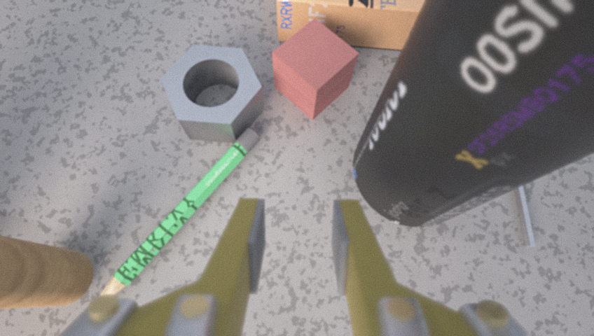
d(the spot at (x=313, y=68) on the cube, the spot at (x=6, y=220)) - 14.7 cm.
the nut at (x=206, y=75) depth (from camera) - 16.6 cm.
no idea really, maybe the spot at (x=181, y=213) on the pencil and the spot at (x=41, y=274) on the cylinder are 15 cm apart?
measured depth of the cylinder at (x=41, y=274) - 11.4 cm.
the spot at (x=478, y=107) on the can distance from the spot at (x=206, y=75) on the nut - 13 cm.
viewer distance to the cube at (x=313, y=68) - 14.9 cm.
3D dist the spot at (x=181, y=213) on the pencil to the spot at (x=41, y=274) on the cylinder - 5 cm.
